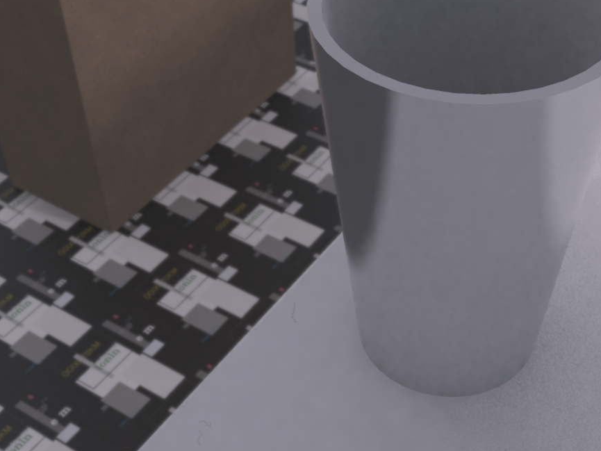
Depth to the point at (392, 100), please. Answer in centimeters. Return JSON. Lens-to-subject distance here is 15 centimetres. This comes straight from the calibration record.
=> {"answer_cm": 15}
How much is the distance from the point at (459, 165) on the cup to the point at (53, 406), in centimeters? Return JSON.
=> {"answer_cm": 98.1}
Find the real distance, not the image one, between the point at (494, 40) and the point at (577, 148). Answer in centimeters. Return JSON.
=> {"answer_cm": 3.9}
